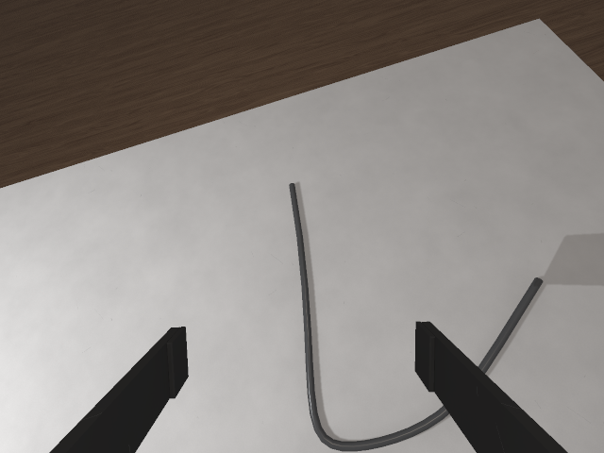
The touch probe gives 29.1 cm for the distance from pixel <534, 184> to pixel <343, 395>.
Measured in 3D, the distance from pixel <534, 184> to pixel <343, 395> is 29.1 cm.
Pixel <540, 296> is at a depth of 29.1 cm.
